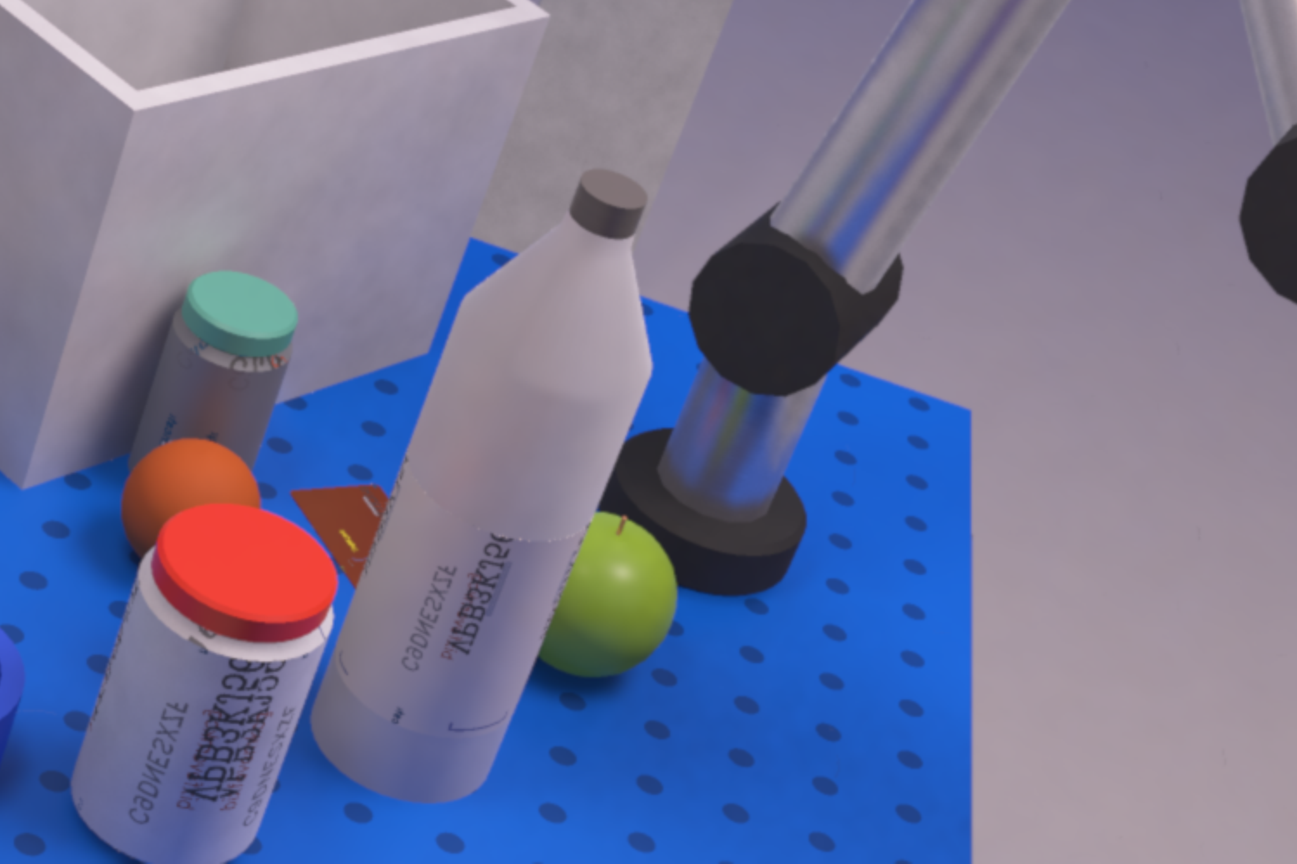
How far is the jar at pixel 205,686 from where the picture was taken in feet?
4.4 feet
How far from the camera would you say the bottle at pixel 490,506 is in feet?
4.6 feet
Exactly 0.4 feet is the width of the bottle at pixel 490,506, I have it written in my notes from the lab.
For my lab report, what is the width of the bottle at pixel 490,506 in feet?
0.4 feet
